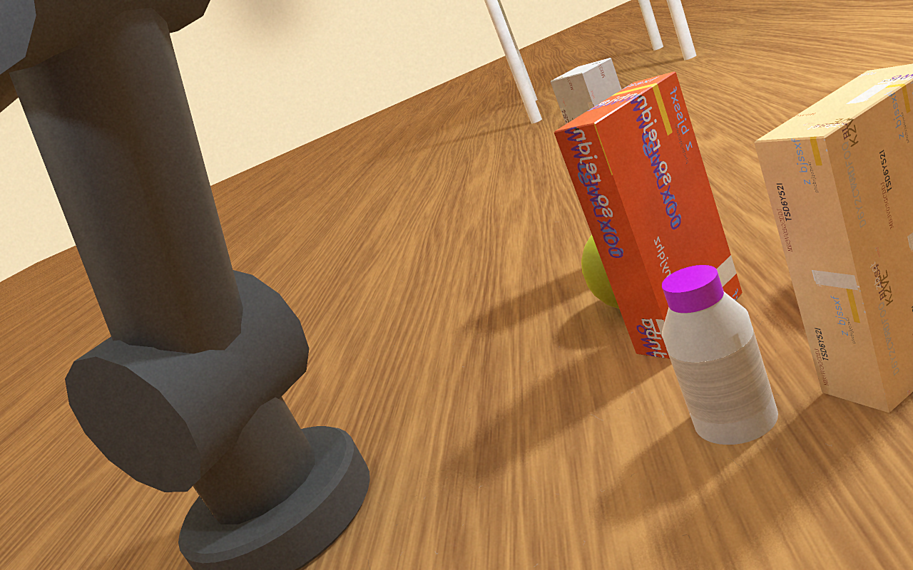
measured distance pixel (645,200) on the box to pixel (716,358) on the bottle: 0.134 metres
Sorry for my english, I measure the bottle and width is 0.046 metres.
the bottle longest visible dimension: 0.104 metres
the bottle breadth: 0.046 metres
